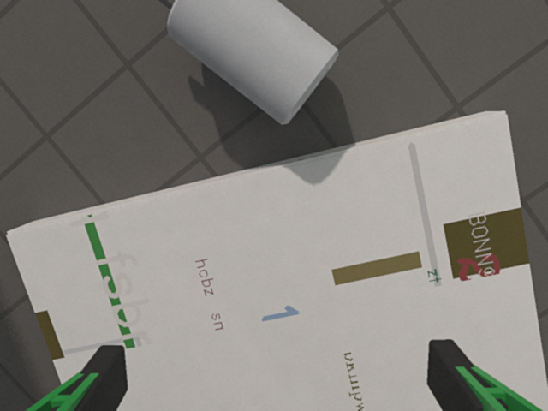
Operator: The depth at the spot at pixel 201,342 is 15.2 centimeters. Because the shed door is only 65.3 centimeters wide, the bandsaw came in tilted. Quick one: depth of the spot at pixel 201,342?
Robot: 15.2 centimeters
